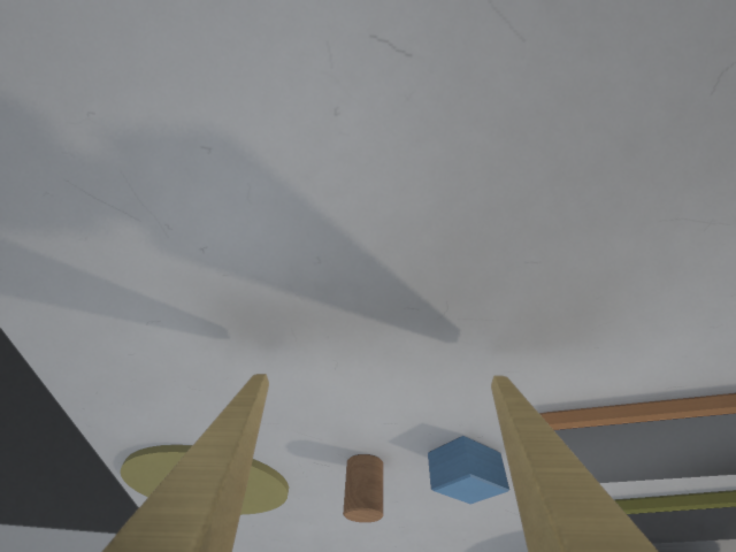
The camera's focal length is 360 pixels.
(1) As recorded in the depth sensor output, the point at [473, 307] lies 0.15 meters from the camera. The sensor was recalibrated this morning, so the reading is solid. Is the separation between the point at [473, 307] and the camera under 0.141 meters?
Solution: No.
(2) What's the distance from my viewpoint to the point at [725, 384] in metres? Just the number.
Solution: 0.179
